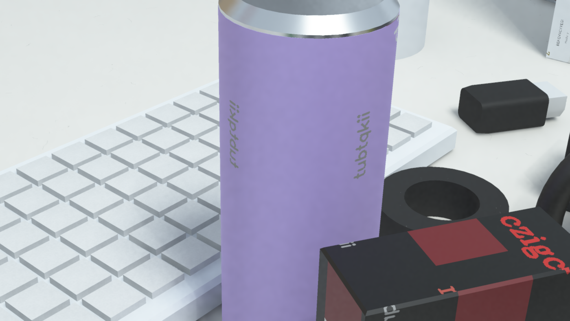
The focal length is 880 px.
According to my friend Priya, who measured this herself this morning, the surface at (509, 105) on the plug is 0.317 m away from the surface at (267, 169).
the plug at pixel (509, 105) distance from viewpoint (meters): 0.61
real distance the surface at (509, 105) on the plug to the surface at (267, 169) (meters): 0.317
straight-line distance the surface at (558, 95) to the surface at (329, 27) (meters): 0.363
